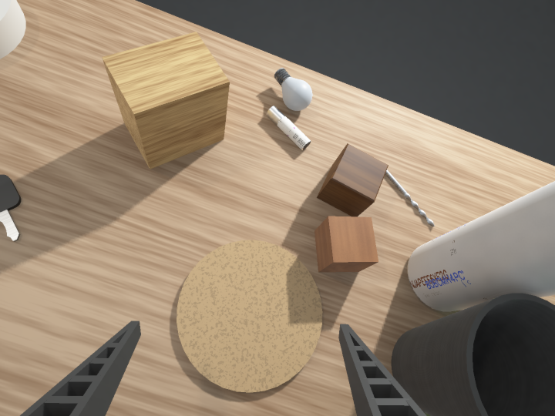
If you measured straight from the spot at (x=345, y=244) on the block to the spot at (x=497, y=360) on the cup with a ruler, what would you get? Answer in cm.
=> 11.8 centimeters.
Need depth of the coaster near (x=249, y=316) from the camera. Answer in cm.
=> 22.8 centimeters.
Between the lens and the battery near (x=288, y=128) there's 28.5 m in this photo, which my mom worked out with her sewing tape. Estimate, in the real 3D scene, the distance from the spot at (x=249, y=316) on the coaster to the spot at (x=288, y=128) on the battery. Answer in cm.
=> 15.1 centimeters.
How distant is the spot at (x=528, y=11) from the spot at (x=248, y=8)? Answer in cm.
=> 141.6 centimeters.
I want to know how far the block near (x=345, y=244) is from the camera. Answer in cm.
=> 23.1 centimeters.
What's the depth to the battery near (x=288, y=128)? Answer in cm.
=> About 28.5 centimeters, going by the photo. Is 28.5 m a typo?
